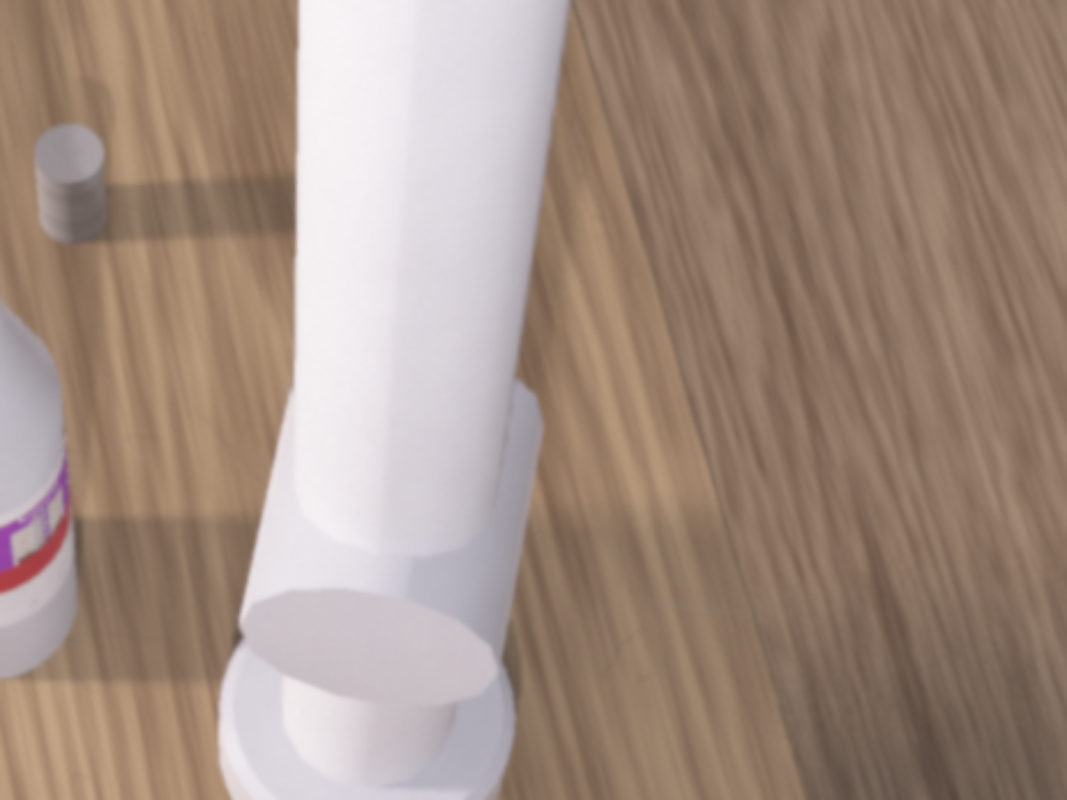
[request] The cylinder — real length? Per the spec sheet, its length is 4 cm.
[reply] 4 cm.
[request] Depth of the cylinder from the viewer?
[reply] 96 cm.
